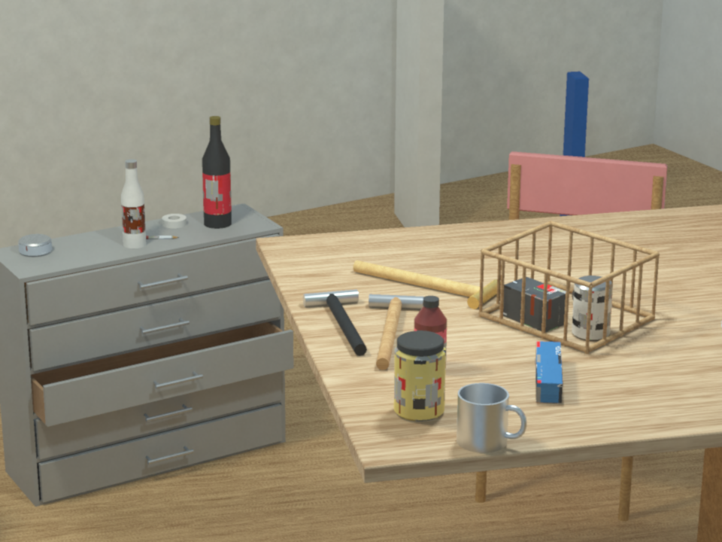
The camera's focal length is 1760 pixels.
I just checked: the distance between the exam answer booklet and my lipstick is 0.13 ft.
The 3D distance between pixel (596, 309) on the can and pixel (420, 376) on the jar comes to 1.6 ft.
